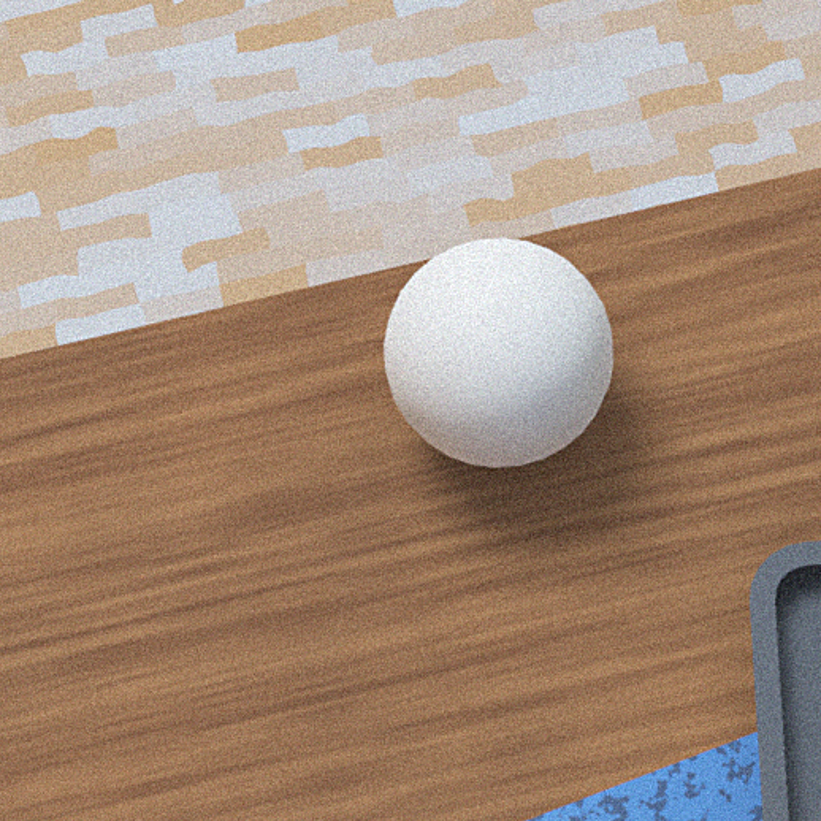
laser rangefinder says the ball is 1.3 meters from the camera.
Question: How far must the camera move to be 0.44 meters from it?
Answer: 0.86 meters

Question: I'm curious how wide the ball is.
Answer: 0.06 meters

